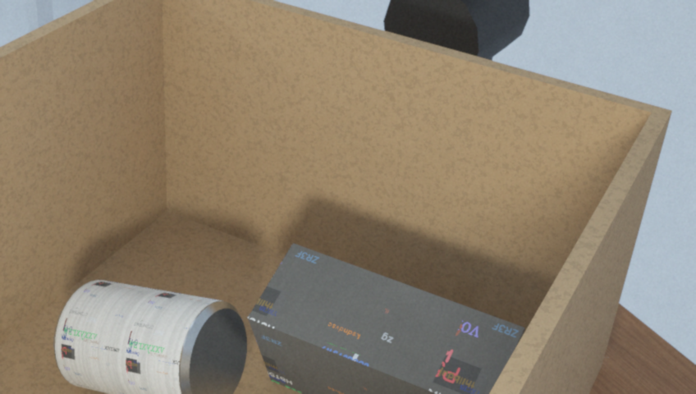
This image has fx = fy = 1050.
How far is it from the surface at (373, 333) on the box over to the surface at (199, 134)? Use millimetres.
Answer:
Roughly 276 millimetres
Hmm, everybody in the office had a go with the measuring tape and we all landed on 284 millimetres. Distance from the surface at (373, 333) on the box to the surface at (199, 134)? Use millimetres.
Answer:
284 millimetres
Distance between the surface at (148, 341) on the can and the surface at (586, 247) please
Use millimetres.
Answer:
Roughly 291 millimetres
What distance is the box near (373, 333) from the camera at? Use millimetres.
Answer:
Roughly 684 millimetres
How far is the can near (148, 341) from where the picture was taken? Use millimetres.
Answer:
Roughly 680 millimetres
